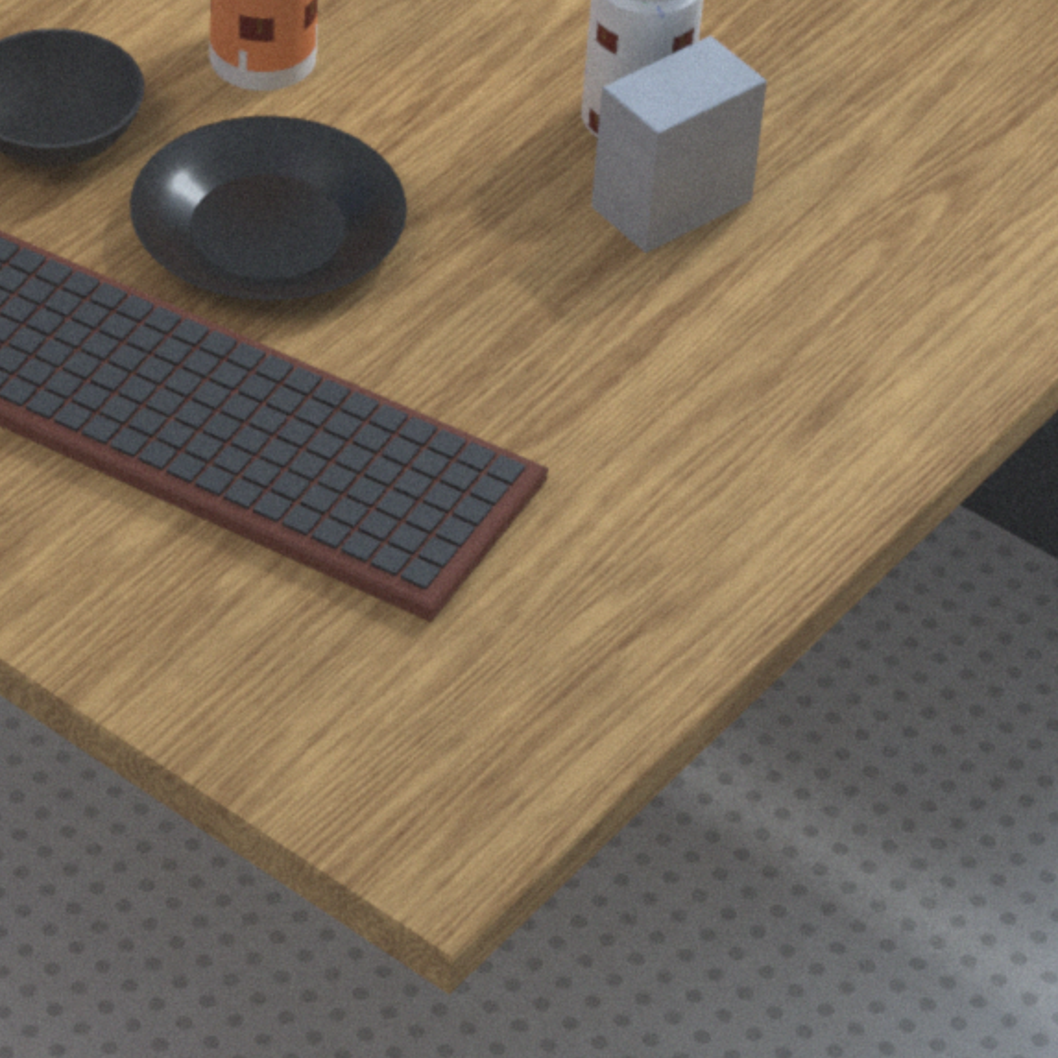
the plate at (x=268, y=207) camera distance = 9 ft
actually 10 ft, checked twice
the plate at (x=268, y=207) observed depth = 10 ft
